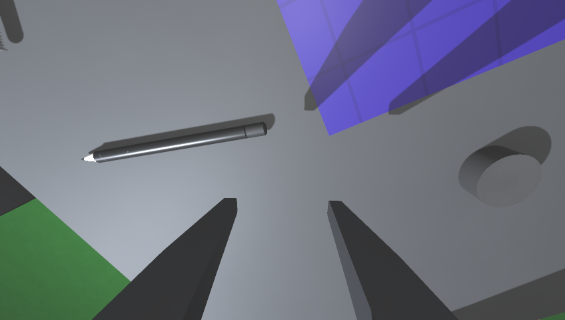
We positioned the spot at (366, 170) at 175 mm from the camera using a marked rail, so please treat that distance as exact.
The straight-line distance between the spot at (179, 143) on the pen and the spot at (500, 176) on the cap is 222 mm.
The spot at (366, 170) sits 175 mm from the camera.
